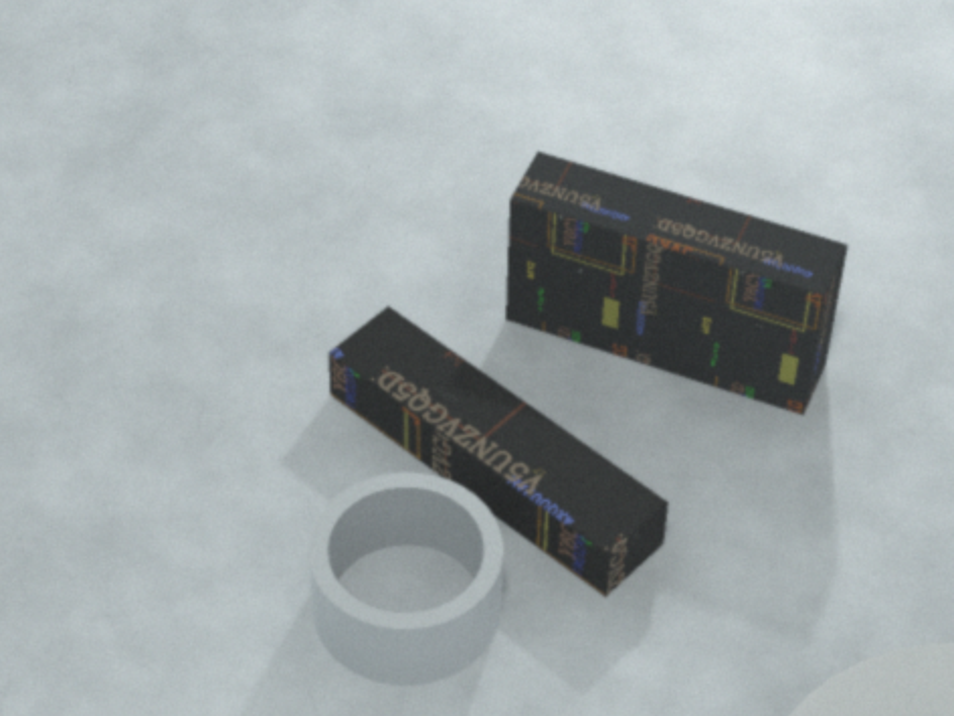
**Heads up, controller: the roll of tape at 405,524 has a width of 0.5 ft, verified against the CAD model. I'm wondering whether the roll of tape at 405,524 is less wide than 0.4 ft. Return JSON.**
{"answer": false}

